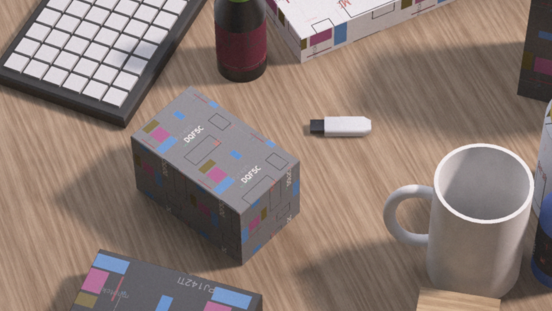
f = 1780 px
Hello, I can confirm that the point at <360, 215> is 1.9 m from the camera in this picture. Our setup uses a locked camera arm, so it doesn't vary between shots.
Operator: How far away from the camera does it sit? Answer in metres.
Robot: 1.9 m
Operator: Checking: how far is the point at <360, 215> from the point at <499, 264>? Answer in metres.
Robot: approx. 0.2 m
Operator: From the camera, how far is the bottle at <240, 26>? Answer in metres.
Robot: approx. 1.9 m
